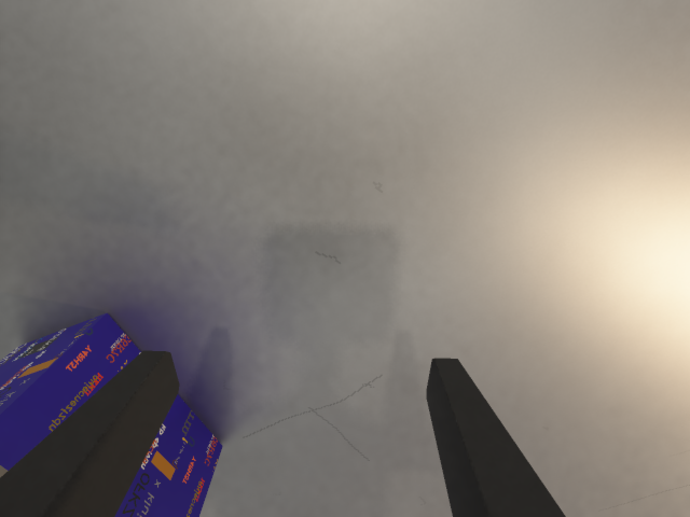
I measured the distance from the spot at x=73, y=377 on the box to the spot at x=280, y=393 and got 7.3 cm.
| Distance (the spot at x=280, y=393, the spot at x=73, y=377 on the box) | 7.3 cm |
